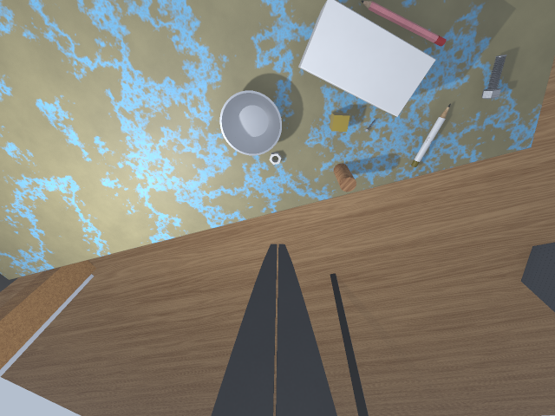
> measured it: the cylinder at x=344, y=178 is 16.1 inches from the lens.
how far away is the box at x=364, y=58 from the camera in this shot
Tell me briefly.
The depth at the box at x=364, y=58 is 11.9 inches.
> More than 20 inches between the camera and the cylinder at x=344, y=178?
nope
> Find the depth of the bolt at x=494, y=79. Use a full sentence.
The range from the camera to the bolt at x=494, y=79 is 14.4 inches.
